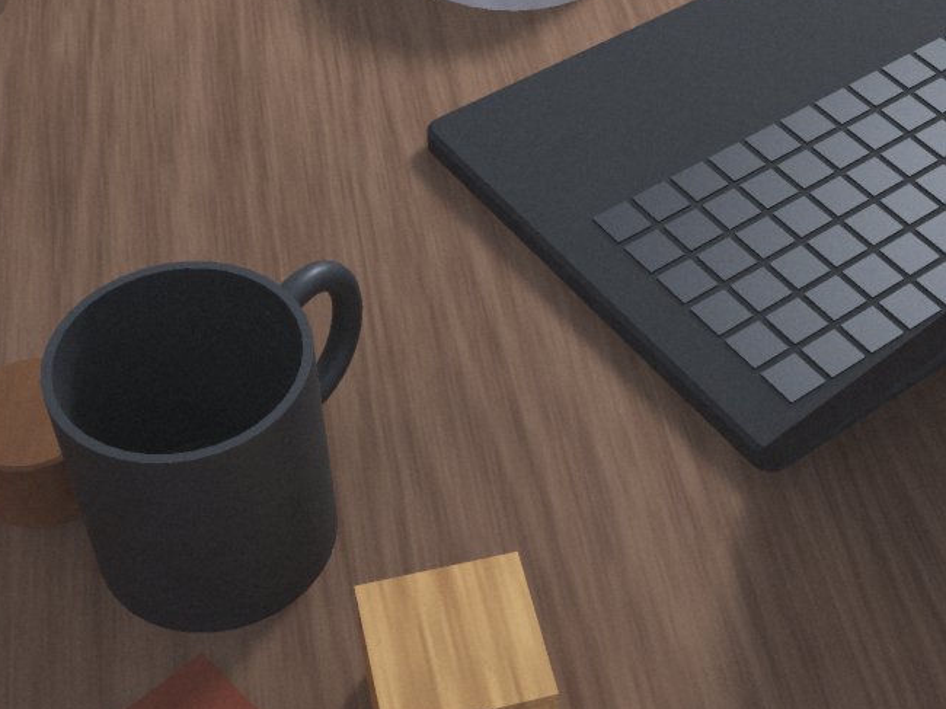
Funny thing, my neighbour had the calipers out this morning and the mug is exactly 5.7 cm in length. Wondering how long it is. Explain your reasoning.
True size = 5.7 cm (given)
No estimate is needed, so the answer is 5.7 cm.
